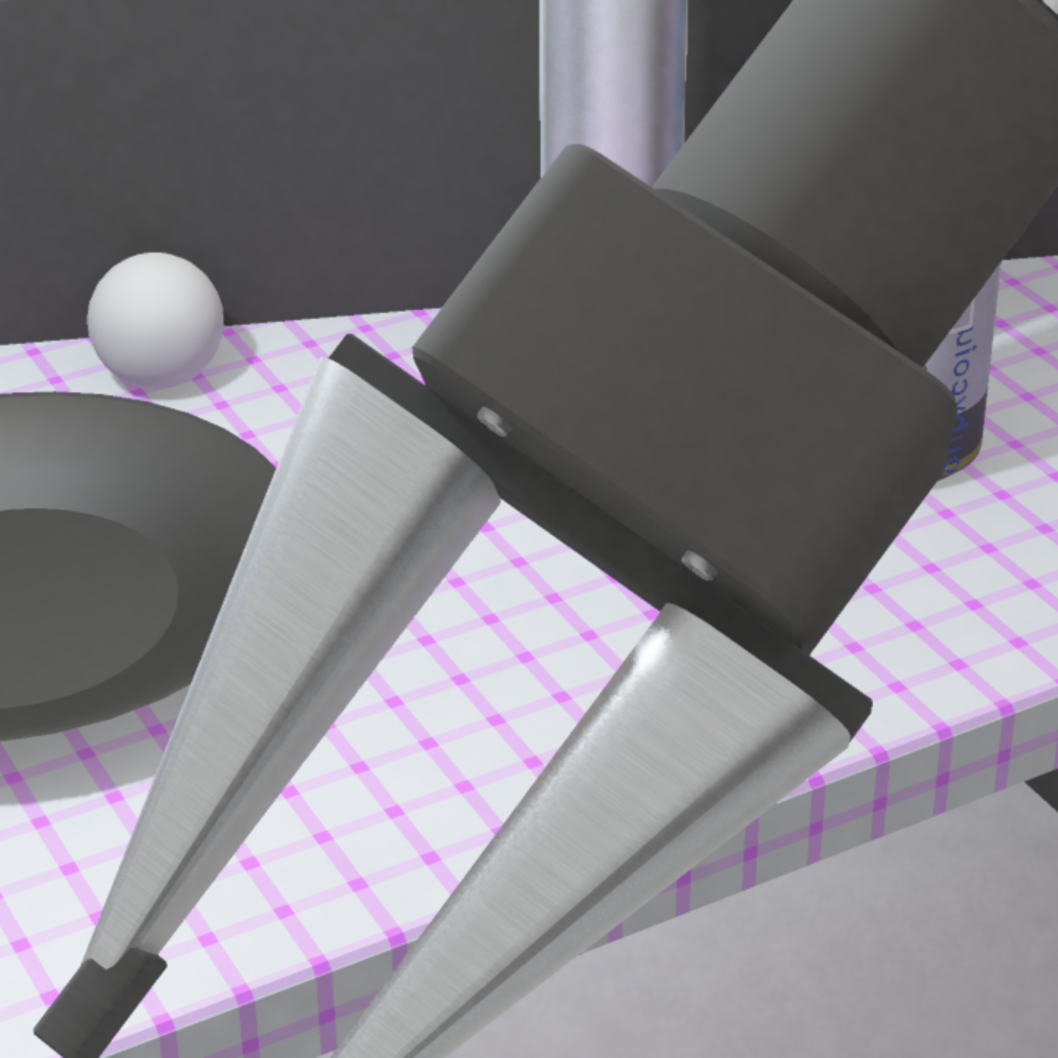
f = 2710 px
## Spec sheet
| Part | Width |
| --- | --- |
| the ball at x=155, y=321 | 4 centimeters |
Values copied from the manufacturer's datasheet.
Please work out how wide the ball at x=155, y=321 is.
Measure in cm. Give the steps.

Actual size = 4.0 cm (from the question)
No estimate is needed, so the answer is 4.0 cm.
